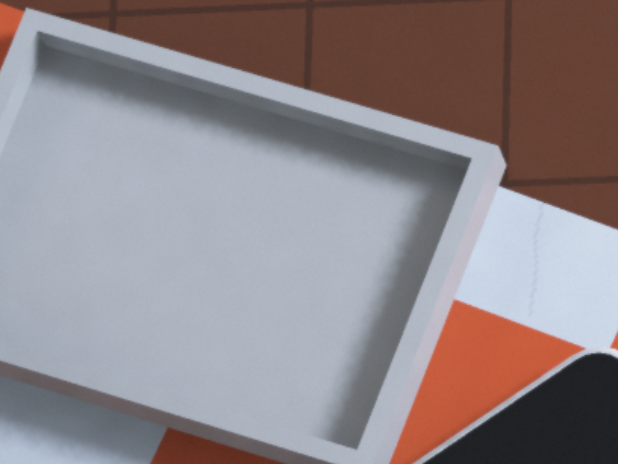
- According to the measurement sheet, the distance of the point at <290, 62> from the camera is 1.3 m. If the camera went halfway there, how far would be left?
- 0.65 m
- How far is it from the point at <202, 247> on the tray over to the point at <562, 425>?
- 0.07 m
